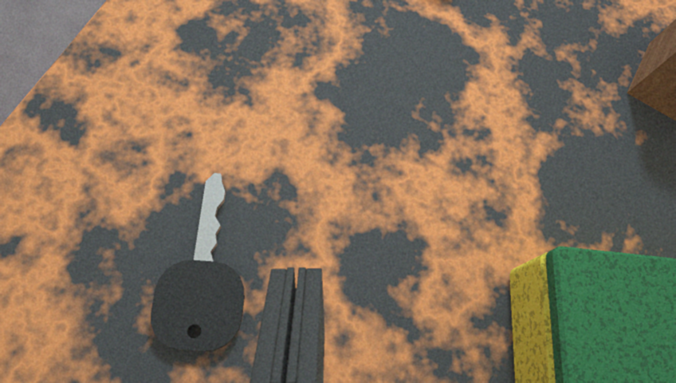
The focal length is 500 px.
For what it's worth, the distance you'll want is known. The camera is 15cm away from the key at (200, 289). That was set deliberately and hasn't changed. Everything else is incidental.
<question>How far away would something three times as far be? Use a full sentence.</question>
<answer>Going by the figure you gave, it's 45cm.</answer>
